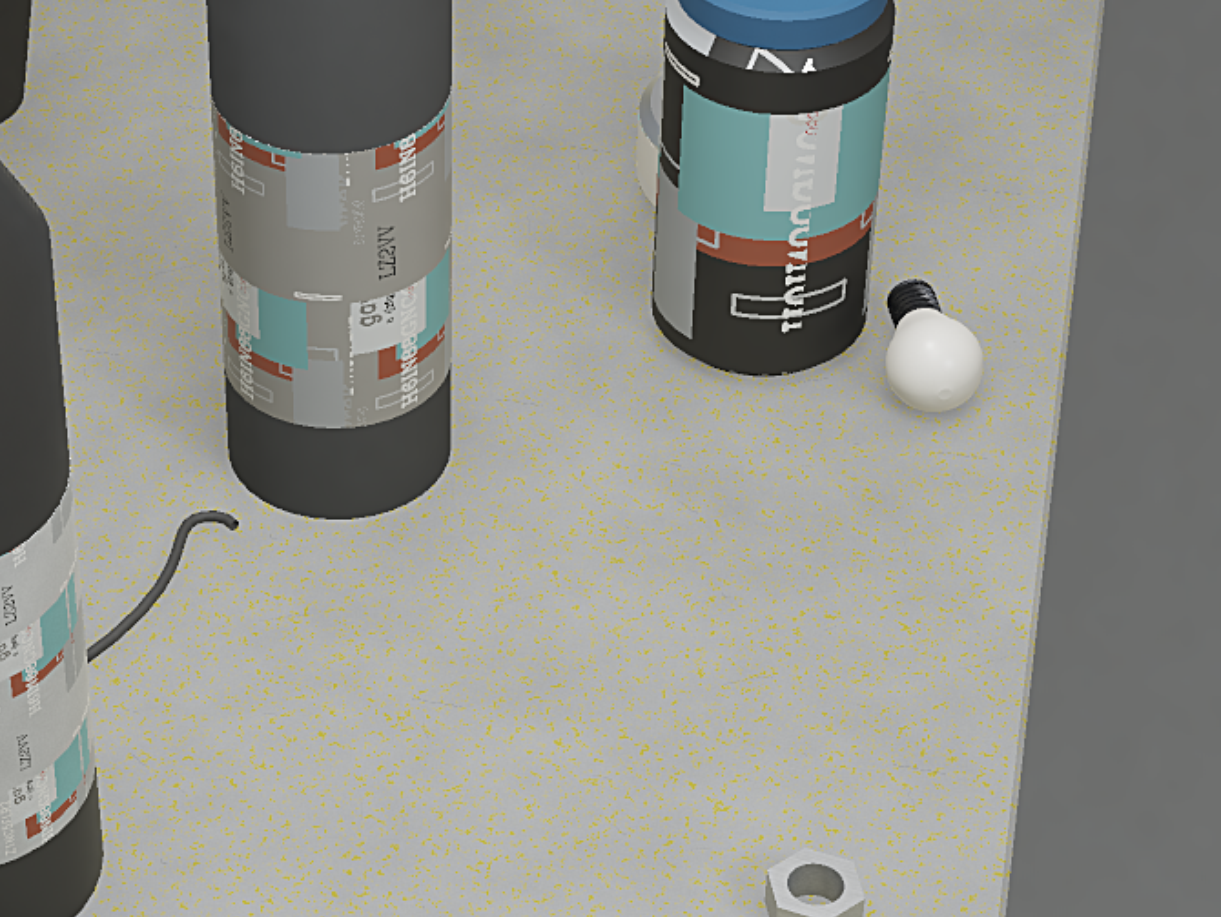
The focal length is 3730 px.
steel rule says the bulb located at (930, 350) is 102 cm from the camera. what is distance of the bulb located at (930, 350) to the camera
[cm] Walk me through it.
Depth ≈ 102.0 cm (as stated)
There's nothing to calculate: the depth is 102.0 cm.
